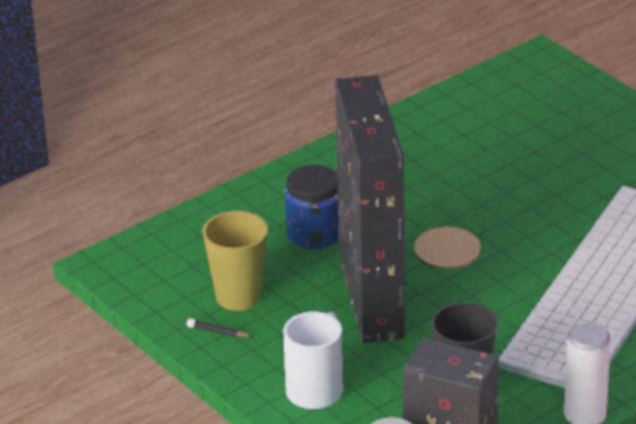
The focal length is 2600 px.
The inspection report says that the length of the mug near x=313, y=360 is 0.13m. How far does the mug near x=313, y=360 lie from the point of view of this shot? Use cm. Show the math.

Physical size = 13.0 cm (from the question)
Endpoints: (312, 313), (315, 407)
Size in the image = sqrt((315 - 312)^2 + (407 - 313)^2) = 94 px
Distance = focal length * physical size / size in the image = 2600 * 13.0 / 94 = 359.6 cm
